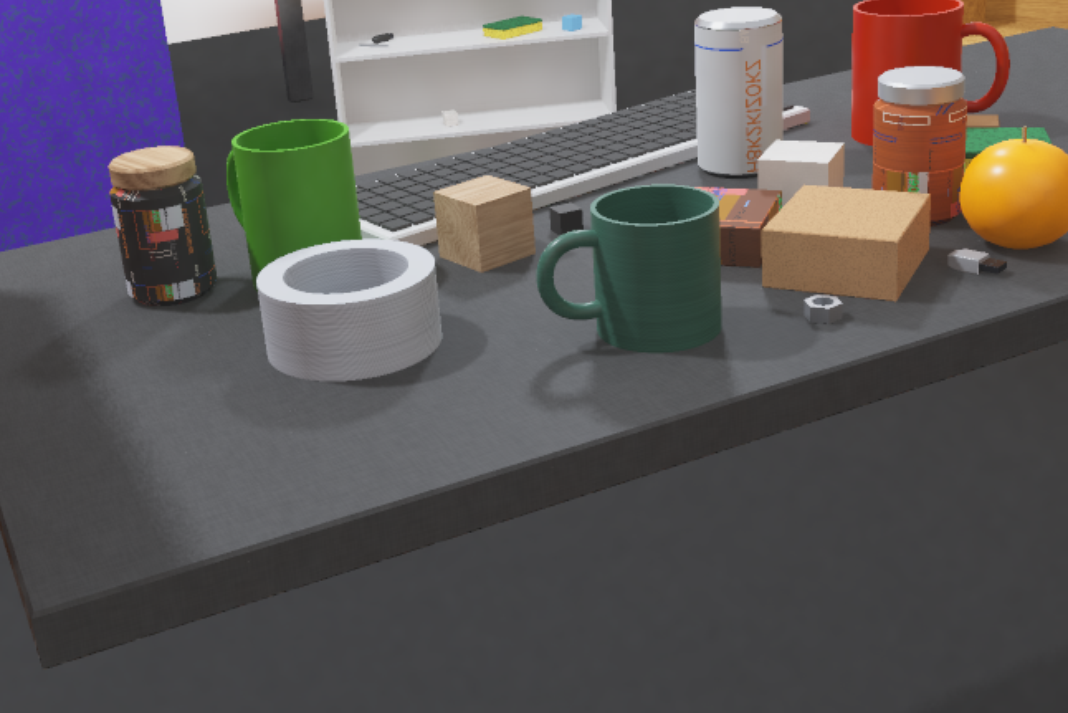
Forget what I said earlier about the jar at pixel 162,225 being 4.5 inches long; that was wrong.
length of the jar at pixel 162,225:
4.1 inches
